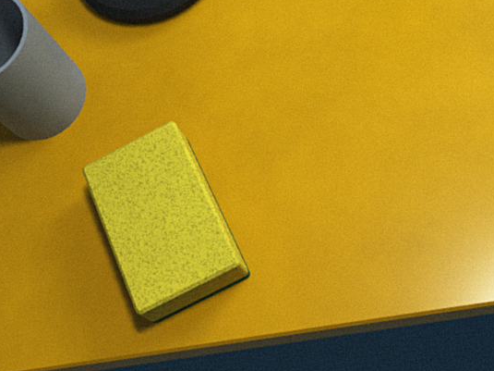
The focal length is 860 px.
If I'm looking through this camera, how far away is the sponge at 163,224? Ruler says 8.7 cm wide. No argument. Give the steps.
True size: about 8.7 cm (as stated)
Edges: (112, 246), (214, 198)
Apparent size = sqrt((214 - 112)^2 + (246 - 198)^2) = 113 px
Distance = focal length * true size / apparent size = 860 * 8.7 / 113 = 66.2 cm
